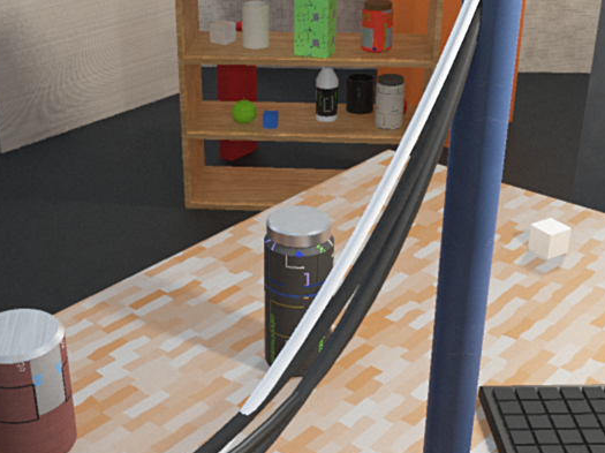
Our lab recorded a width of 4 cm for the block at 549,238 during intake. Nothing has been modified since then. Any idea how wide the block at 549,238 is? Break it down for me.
Actual span ≈ 4.0 cm (from the question)
There's nothing to calculate: the width is 4.0 cm.
